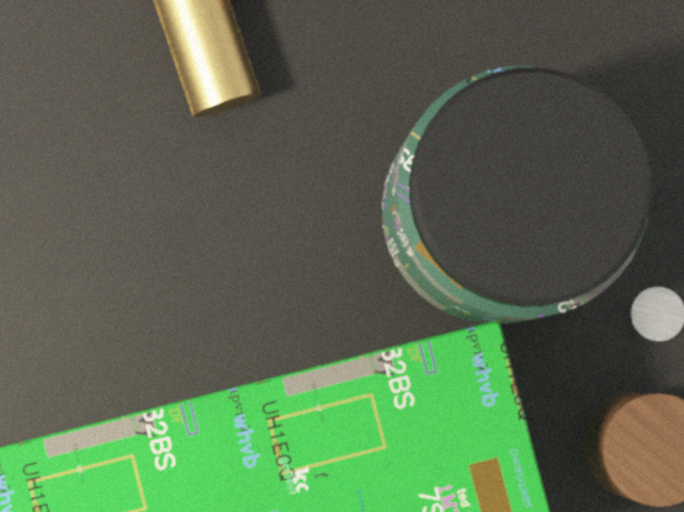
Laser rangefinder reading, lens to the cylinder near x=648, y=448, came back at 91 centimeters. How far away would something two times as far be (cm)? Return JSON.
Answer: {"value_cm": 182}
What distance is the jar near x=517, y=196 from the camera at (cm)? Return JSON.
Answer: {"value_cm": 83}
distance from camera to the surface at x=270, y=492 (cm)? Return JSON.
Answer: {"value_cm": 86.6}
